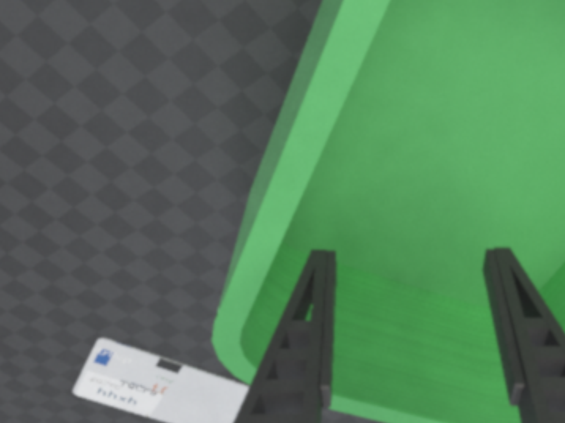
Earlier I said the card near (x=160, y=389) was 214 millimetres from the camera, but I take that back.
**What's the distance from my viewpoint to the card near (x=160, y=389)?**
The distance from the camera to the card near (x=160, y=389) is 317 millimetres.

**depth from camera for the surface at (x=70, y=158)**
The surface at (x=70, y=158) has a depth from the camera of 224 millimetres.

